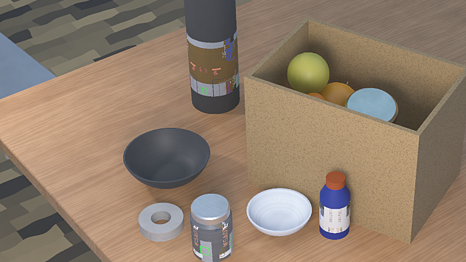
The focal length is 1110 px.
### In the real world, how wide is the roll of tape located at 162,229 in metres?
It measures about 0.07 m.

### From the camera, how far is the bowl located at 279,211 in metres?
About 1.81 m.

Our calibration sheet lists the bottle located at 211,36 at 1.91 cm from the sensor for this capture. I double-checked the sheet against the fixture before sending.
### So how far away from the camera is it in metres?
I think there's been a mix-up: it looks like 1.91 m, not 1.91 cm.

